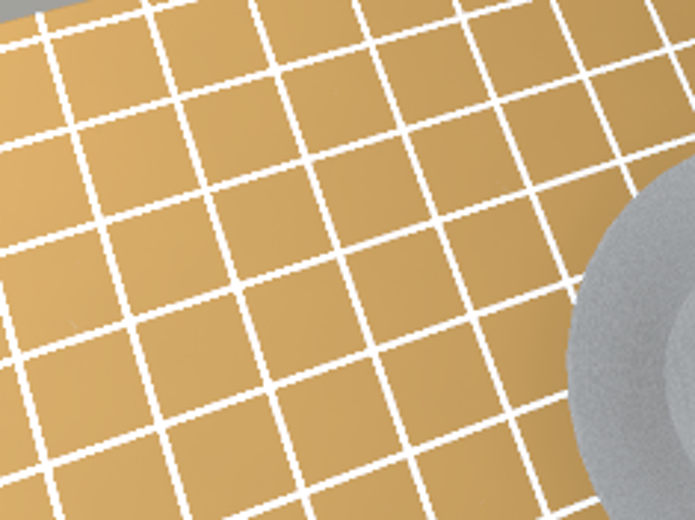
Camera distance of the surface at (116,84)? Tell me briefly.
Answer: Approximately 0.47 m.
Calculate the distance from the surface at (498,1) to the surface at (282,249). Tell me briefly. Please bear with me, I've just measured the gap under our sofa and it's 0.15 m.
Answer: I get 0.16 m.
